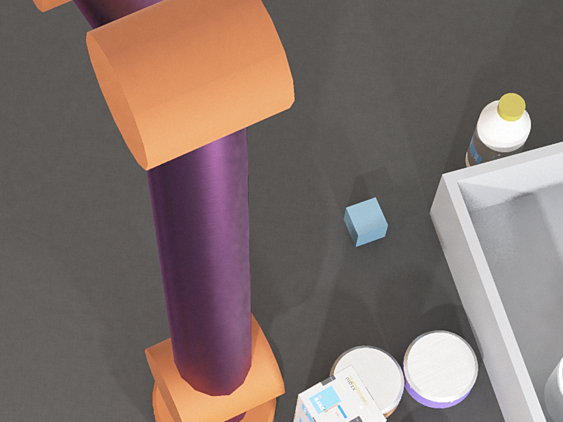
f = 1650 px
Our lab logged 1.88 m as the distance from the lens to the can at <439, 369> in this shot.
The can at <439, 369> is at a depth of 1.88 m.
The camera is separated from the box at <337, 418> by 1.68 m.
